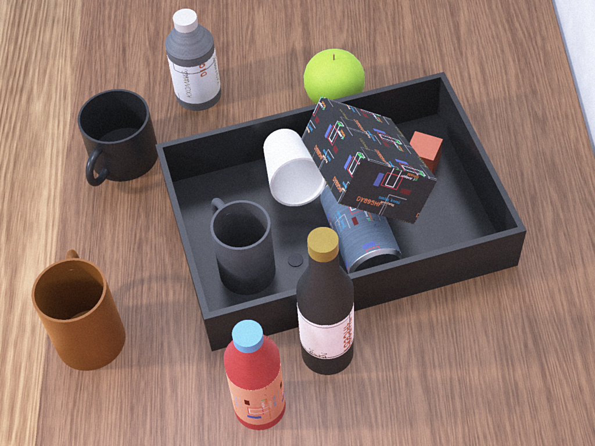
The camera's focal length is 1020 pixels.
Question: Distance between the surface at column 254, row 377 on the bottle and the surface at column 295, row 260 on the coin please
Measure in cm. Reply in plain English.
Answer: My estimate is 24.7 cm.

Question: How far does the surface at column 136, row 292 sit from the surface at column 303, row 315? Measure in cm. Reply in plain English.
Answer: I get 25.8 cm.

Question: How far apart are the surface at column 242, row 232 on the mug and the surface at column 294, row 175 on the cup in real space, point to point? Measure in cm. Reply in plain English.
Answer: Approximately 11.3 cm.

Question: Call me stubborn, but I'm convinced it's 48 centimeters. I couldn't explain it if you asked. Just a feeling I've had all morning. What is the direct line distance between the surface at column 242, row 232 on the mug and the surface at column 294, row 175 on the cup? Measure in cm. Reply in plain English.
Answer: Around 11.3 cm.

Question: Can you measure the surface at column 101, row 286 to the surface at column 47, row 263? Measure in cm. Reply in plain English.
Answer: Somewhere around 120.3 cm.

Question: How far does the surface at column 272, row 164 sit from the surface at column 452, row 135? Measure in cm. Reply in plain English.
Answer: Around 25.3 cm, point to point.

